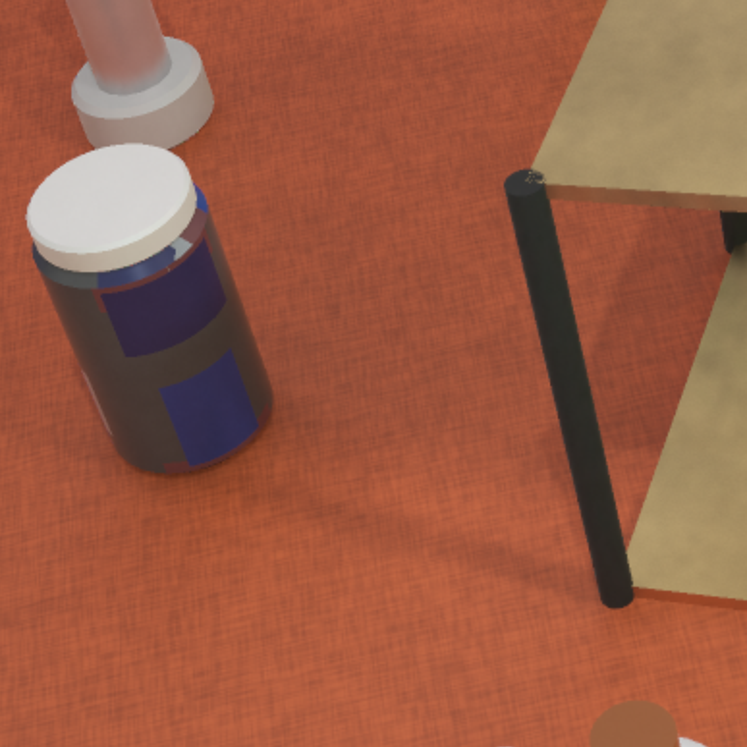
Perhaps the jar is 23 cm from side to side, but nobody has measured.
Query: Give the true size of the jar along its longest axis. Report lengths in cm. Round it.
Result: 16 cm
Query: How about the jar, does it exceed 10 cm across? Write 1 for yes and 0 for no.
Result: 0
